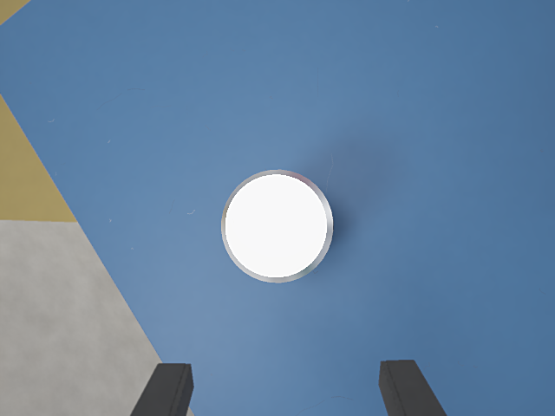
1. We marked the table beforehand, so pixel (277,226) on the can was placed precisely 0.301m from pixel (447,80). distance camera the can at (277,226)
It's 0.319m away.
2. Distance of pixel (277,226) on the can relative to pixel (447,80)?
According to the information above, 0.301m.
